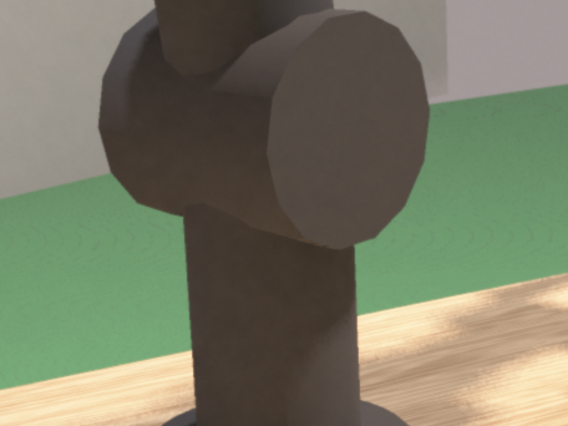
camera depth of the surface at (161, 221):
449.3 centimetres
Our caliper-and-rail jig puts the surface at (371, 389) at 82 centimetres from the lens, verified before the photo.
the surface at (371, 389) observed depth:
82 centimetres
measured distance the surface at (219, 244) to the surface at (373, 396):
22 centimetres
